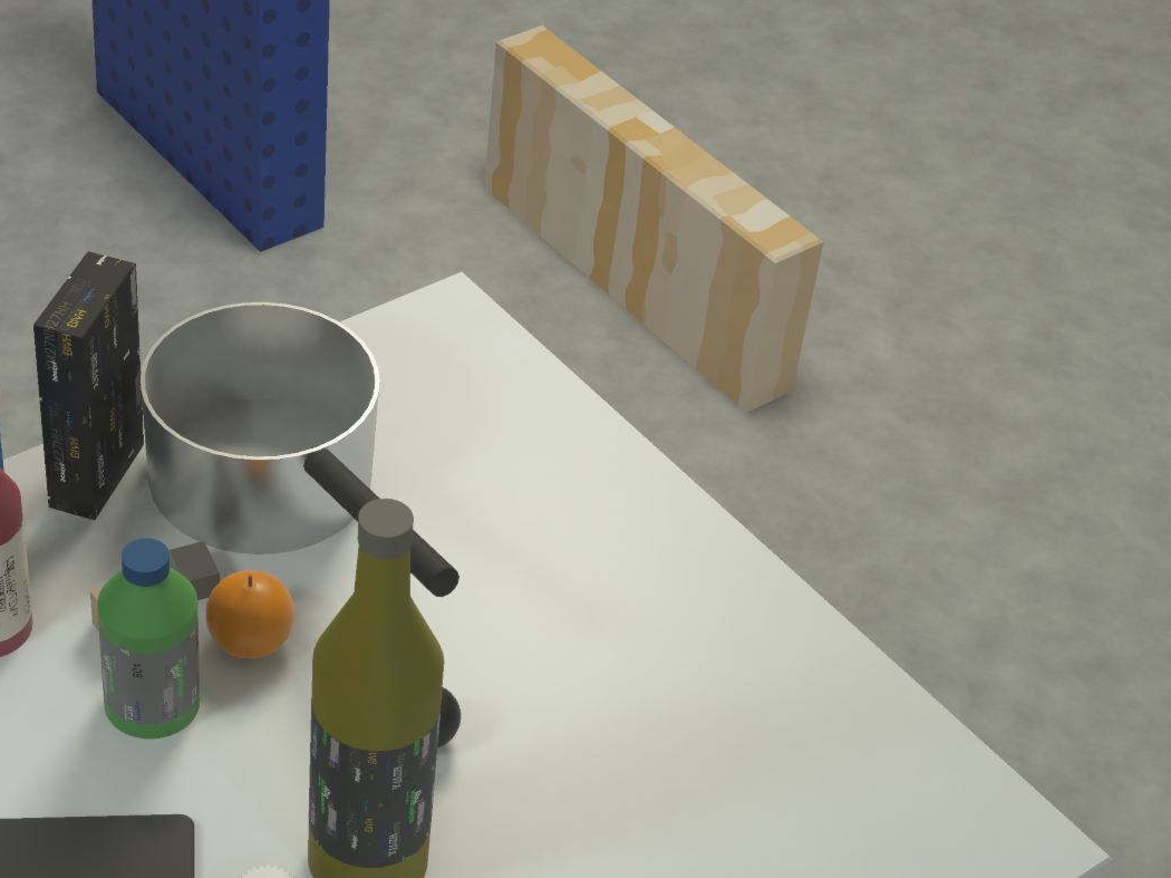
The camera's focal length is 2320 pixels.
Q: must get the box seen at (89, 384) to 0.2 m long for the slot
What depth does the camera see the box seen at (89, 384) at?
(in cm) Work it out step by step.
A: Physical size: about 19.1 cm
Endpoints: (83, 258), (94, 519)
Size in the image = sqrt((94 - 83)^2 + (519 - 258)^2) = 261 px
Depth = focal length * physical size / size in the image = 2320 * 19.1 / 261 = 169.8 cm
